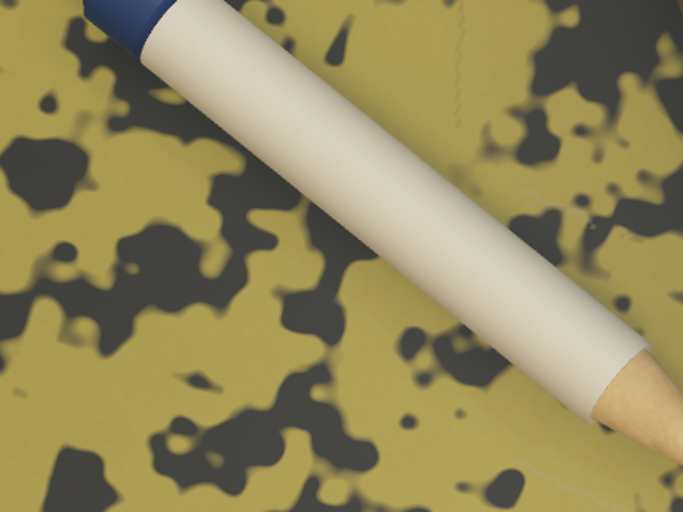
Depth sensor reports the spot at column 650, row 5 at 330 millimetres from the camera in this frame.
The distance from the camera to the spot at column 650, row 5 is 330 millimetres.
